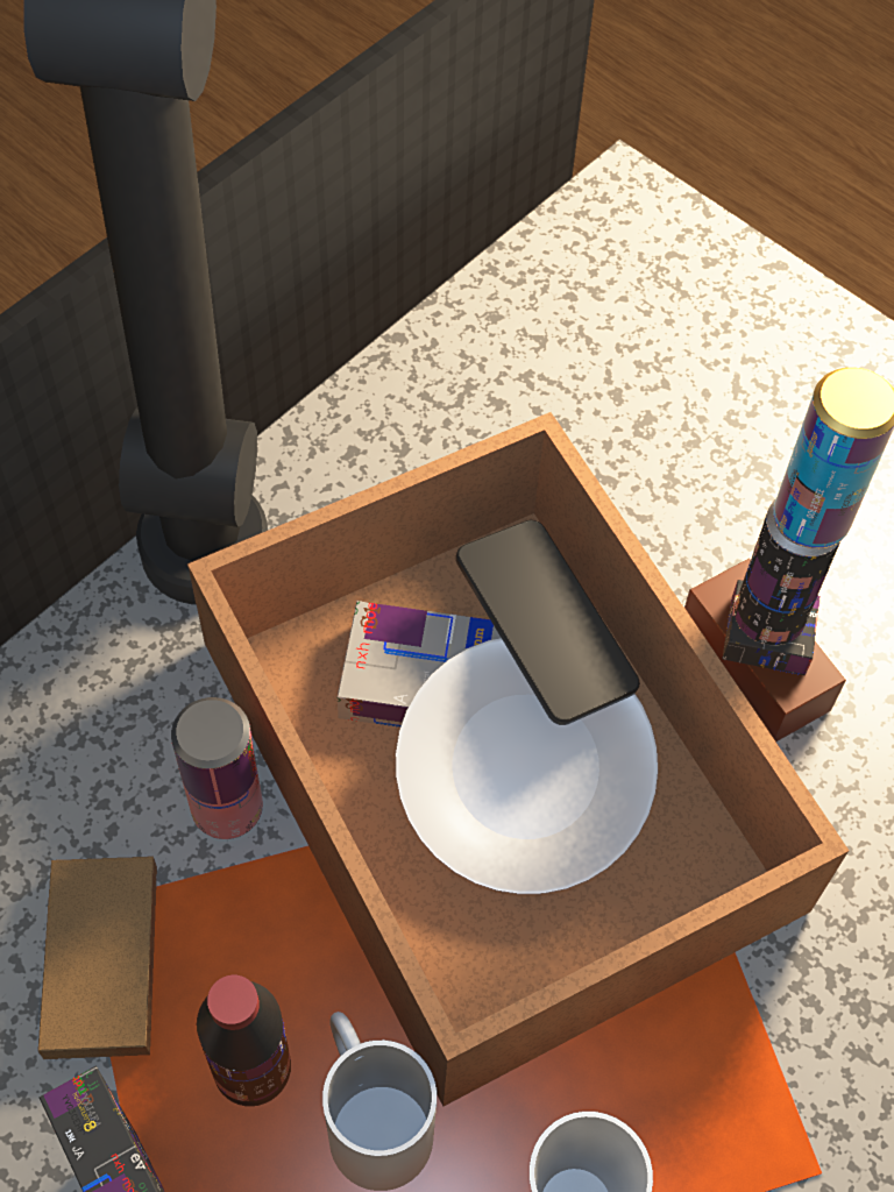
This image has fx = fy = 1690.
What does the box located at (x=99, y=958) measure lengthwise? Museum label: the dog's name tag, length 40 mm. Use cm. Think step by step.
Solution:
Distance from the camera ~ 116.9 cm
Opposite edges: (94, 1055), (101, 858)
Span in the image = sqrt((101 - 94)**2 + (1055 - 858)**2) = 197 px
Physical span = distance from the camera * span in the image / focal length = 116.9 * 197 / 1690 = 13.6 cm
